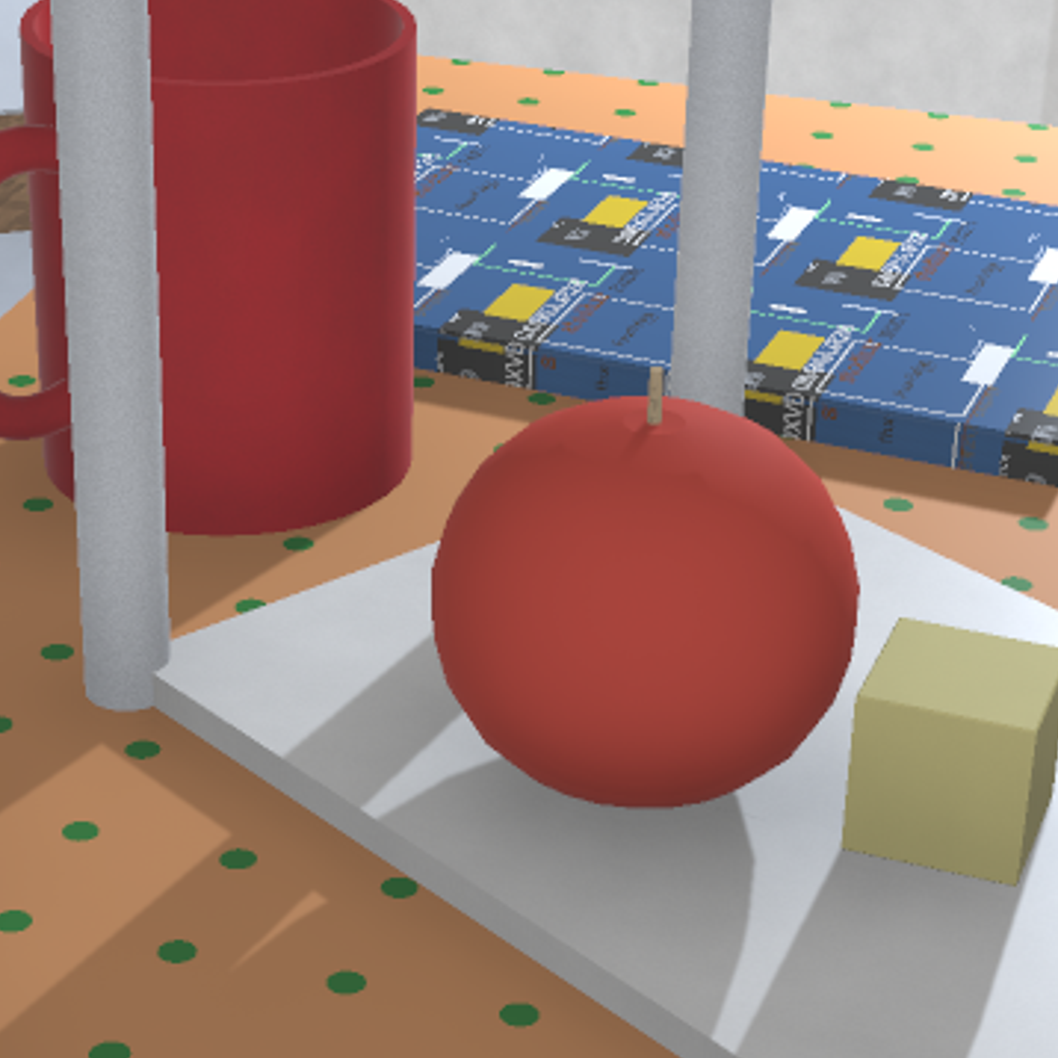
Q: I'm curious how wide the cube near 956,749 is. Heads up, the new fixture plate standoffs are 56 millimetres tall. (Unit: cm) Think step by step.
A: Distance from the camera ≈ 52.4 cm
Edge pixels: (852, 731), (1052, 769)
Apparent span = sqrt((1052 - 852)^2 + (769 - 731)^2) = 204 px
Focal length ≈ 2960 px
Real span = distance from the camera * apparent span / focal length = 52.4 * 204 / 2960 = 3.6 cm
